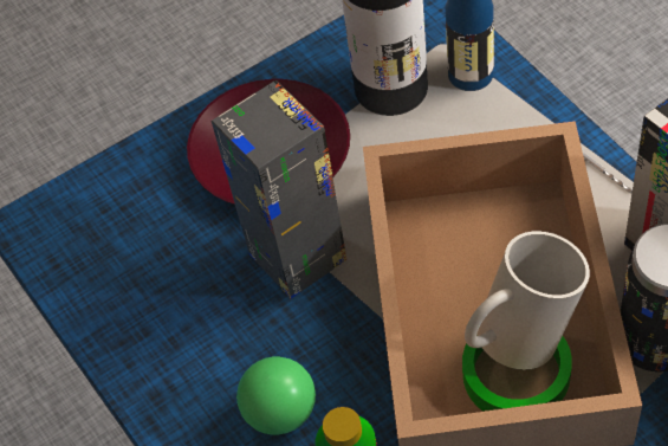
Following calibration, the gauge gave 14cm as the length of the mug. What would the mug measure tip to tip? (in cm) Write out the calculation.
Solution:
True span = 14.0 cm (from the question)
So the length is 14.0 cm.
